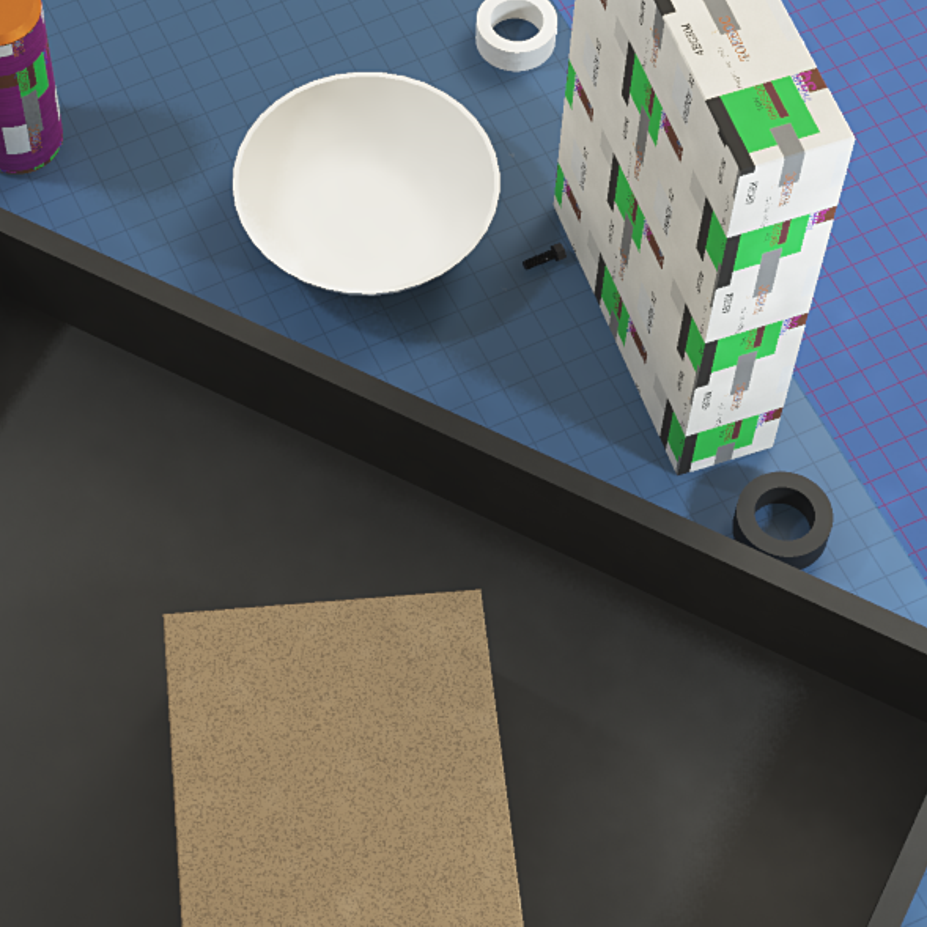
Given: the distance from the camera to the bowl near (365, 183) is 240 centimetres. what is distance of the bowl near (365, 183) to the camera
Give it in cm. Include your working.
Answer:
Depth = 240.0 cm (your figure)
There's nothing to calculate: the depth is 240.0 cm.
